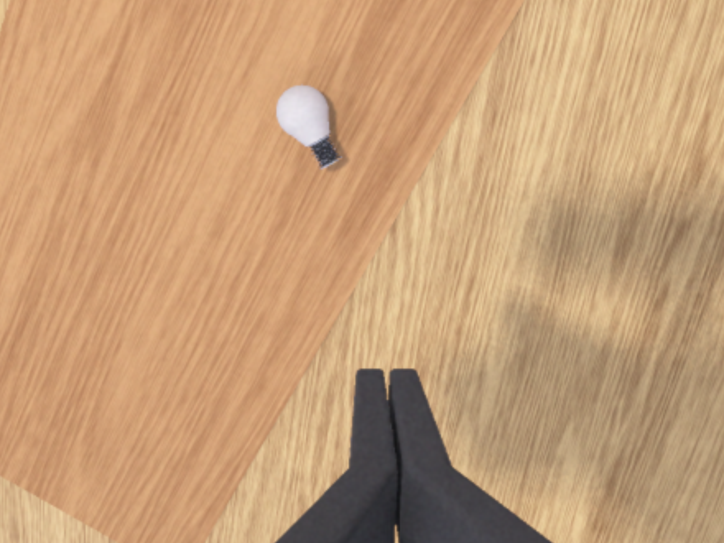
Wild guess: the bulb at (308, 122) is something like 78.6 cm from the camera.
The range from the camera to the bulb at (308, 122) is 28.9 cm.
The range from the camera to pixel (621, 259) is 32.1 cm.
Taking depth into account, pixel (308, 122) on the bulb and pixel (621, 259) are 17.9 cm apart.
